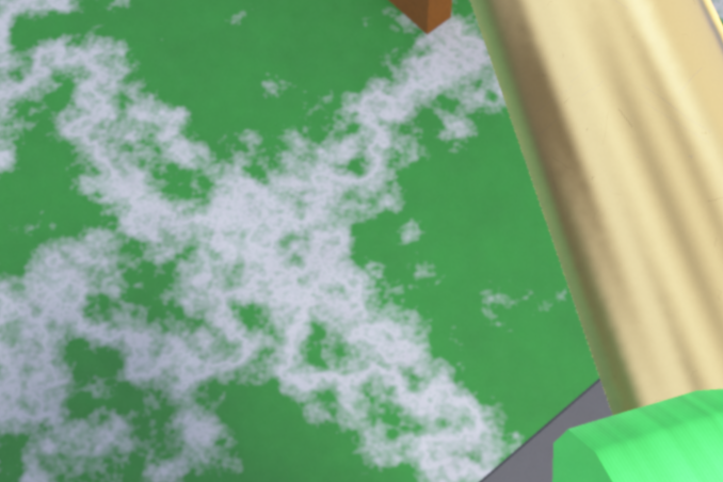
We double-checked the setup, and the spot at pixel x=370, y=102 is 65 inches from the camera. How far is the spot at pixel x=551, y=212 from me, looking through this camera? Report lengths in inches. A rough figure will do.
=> 12 inches
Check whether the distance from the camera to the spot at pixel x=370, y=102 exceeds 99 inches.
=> nope
